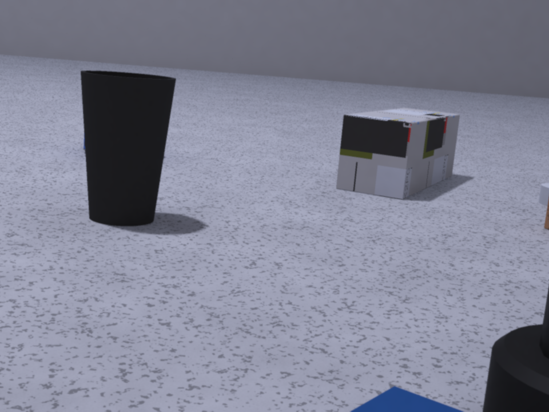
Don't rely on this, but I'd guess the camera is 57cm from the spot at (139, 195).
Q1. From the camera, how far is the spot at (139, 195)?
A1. 58.3cm

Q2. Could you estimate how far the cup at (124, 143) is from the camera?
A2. 56.7cm

